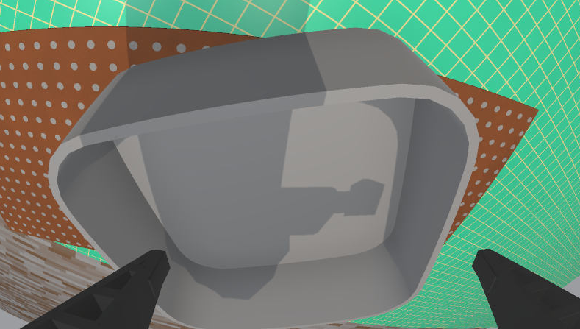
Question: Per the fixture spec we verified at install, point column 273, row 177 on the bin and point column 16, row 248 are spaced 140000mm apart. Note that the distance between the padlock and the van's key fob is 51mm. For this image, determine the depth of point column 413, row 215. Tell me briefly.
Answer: 205mm from the camera.

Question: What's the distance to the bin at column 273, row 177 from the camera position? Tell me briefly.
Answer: It's roughly 211mm from the lens.

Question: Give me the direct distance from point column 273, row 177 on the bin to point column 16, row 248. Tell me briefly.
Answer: I think there's been a mix-up: it looks like 2302mm, not 140000mm.

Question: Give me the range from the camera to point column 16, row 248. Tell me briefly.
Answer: Estimated at 1462mm.

